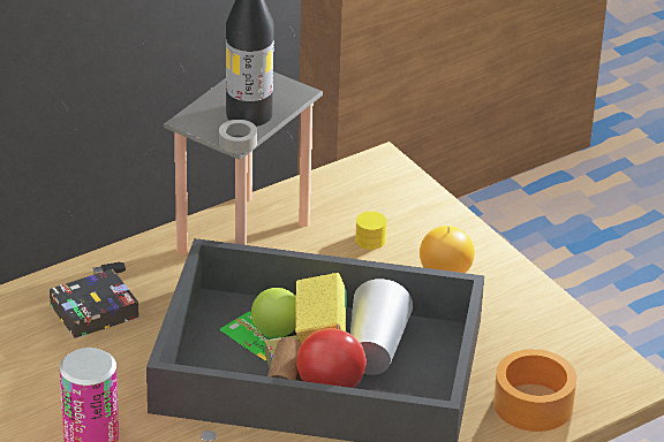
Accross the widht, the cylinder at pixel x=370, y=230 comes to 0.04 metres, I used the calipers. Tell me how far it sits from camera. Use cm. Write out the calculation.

Physical span = 4.0 cm (as stated)
Edges: (356, 229), (385, 231)
Span in the image = √((385 - 356)² + (231 - 229)²) = 29 px
Focal length ≈ 2210 px
Distance from the camera = focal length × physical span / span in the image = 2210 × 4.0 / 29 = 304.8 cm
